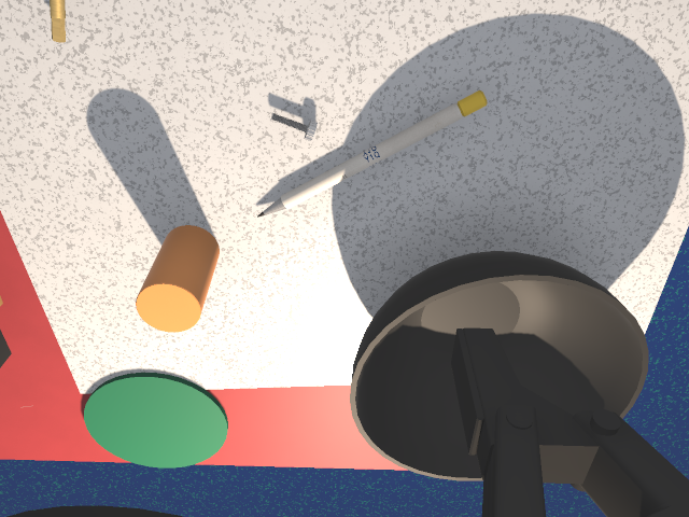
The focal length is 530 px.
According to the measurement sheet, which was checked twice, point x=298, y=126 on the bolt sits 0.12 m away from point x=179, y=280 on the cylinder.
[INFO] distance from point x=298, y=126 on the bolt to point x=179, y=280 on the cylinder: 0.12 m
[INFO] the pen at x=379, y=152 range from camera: 0.335 m
